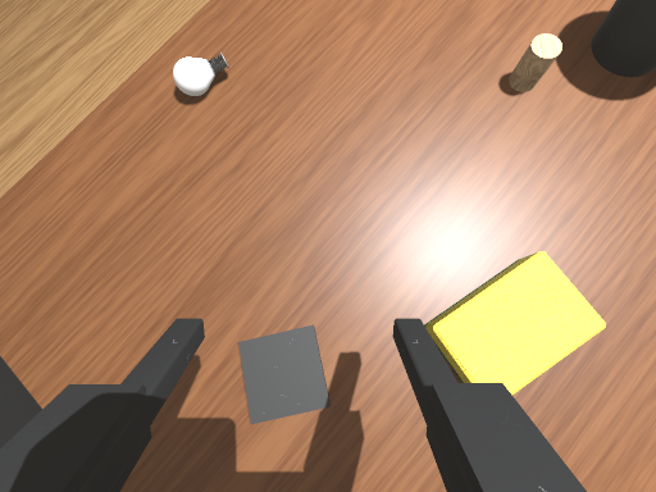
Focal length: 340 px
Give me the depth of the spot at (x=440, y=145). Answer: 27.2 cm
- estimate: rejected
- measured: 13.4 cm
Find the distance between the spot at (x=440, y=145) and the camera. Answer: 13.4 cm
